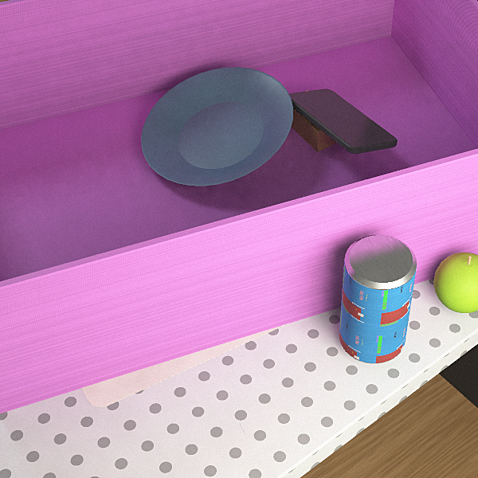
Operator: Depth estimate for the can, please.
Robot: 921 mm
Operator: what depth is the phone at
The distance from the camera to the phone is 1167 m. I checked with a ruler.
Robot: I think there's been a mix-up: it looks like 1167 mm, not 1167 m.
